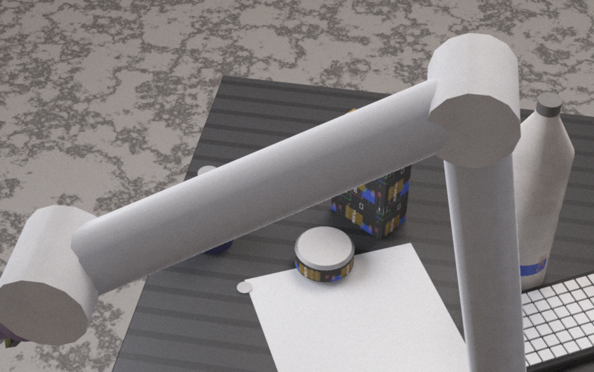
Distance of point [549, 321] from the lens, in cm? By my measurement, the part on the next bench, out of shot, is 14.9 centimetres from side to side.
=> 140.4 centimetres
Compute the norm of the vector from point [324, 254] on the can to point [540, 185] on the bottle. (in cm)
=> 32.2 centimetres
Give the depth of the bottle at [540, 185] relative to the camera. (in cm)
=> 131.6 centimetres
